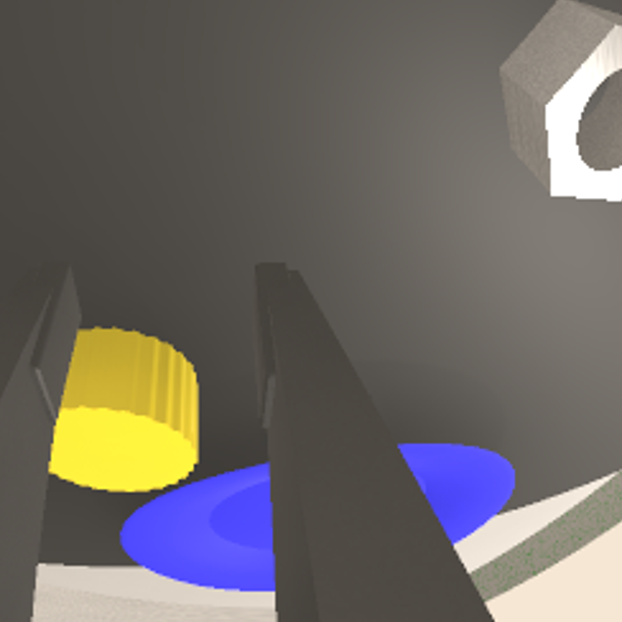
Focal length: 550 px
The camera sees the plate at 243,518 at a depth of 240 millimetres.
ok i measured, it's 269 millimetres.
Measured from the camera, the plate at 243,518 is 269 millimetres away.
